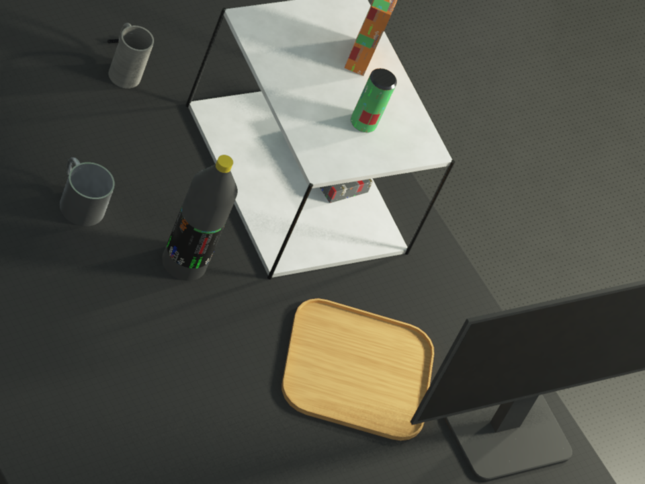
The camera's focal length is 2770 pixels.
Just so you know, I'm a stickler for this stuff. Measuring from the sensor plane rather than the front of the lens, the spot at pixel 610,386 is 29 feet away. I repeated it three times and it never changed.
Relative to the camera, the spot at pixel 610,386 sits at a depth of 29 feet.
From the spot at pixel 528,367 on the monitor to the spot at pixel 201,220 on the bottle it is 3 feet.
